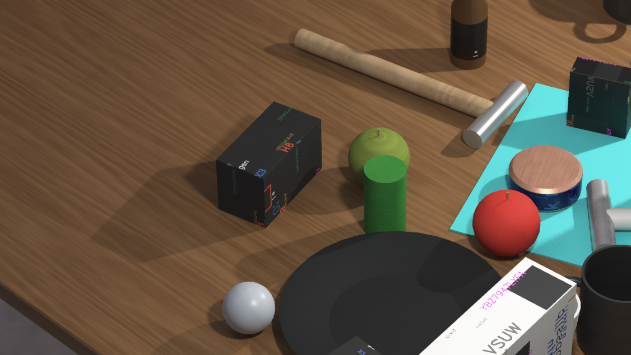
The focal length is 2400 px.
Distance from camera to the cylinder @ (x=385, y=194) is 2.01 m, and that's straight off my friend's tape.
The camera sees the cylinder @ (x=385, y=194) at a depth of 2.01 m.
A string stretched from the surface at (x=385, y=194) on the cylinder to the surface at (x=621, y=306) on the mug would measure 0.24 m.
